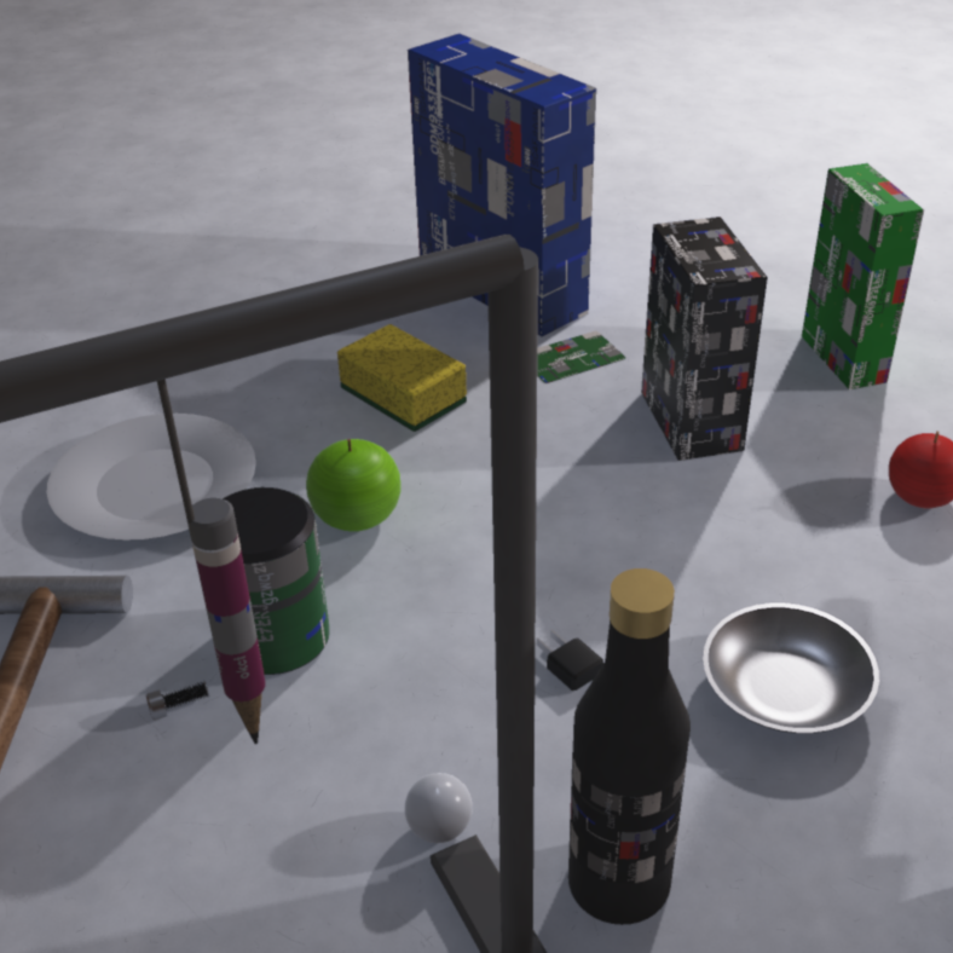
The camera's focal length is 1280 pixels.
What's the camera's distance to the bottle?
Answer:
about 63.1 cm
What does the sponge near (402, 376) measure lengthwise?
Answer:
about 10.8 cm
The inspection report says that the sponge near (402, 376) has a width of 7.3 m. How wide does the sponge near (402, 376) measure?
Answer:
It looks closer to 7.3 cm, so I'd double-check that 7.3 m.
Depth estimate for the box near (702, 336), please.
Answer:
about 97.7 cm
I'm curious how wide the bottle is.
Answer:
about 5.7 cm
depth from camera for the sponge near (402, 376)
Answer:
about 107.3 cm
